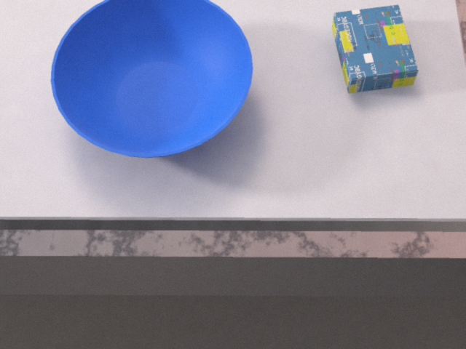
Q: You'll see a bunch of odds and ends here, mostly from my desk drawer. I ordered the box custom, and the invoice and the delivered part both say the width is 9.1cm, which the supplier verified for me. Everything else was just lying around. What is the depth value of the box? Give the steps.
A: True span ≈ 9.1 cm (your figure)
Opposite edges: (339, 57), (408, 39)
Apparent span = √((408 - 339)² + (57 - 39)²) = 71 px
Focal length ≈ 740 px
Distance = focal length × true span / apparent span = 740 × 9.1 / 71 = 94.8 cm
